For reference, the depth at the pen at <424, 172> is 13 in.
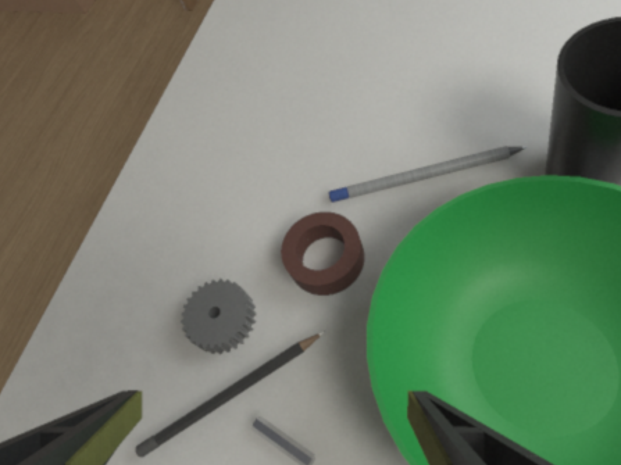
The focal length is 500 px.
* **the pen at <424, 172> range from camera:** 13 in
